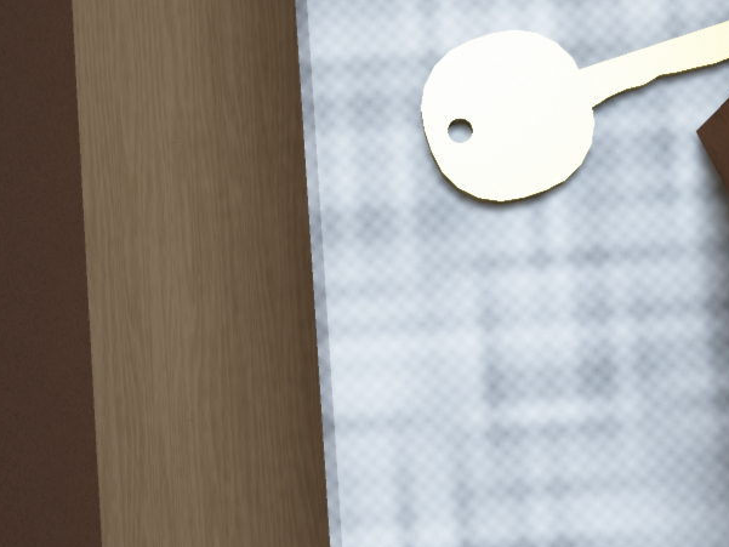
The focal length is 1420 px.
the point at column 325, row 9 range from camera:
22.8 centimetres
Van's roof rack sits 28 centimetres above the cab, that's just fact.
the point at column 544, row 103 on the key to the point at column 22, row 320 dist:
61.9 centimetres
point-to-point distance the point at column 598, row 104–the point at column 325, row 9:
4.6 centimetres
